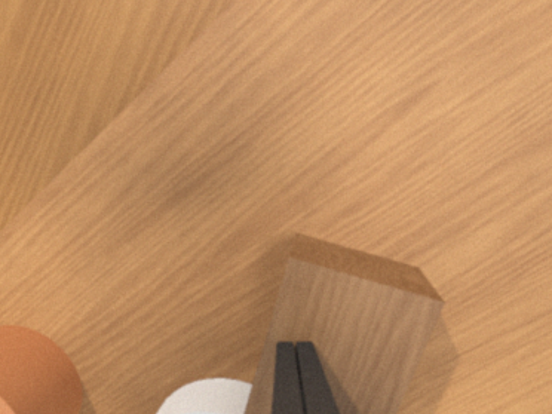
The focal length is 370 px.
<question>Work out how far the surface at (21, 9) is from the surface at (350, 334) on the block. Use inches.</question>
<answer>~5.9 in.</answer>
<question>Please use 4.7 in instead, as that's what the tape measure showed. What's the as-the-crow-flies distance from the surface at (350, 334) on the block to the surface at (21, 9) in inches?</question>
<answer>4.7 in.</answer>
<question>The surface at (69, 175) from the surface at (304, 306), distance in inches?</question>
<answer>~3.1 in.</answer>
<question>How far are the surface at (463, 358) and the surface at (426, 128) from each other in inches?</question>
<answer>~2.5 in.</answer>
